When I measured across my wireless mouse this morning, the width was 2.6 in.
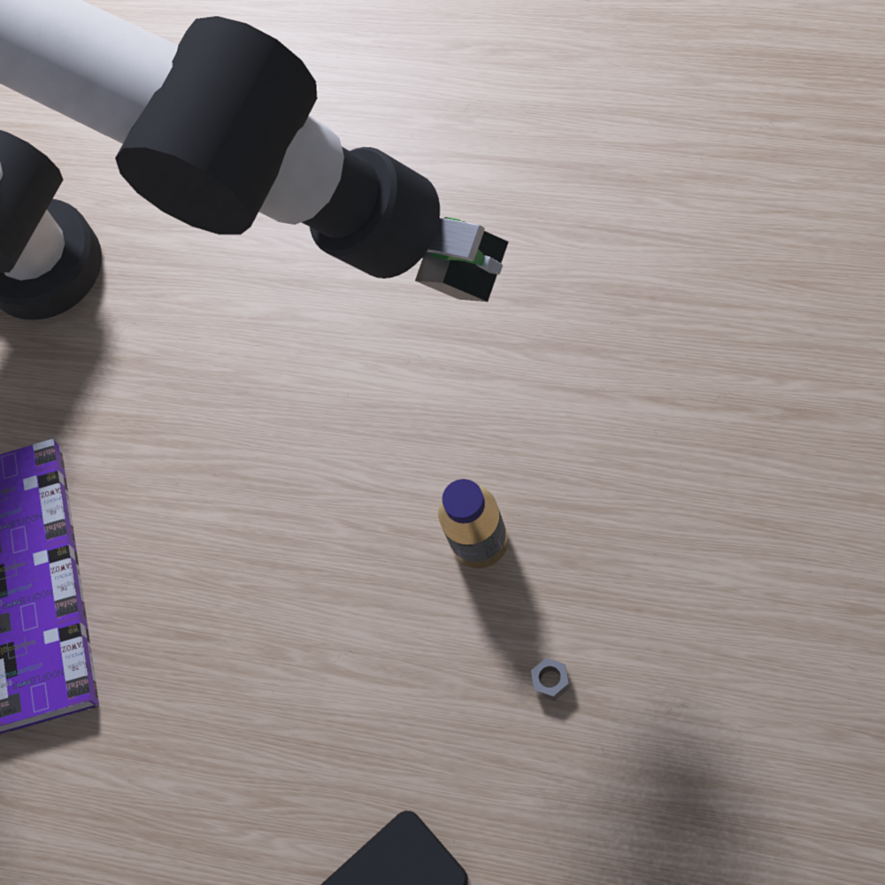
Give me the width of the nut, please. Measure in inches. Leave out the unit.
1
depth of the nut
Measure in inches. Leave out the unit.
46.6
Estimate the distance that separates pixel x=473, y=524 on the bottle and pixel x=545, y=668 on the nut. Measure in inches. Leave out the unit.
4.8
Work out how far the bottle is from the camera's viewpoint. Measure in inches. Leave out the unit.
46
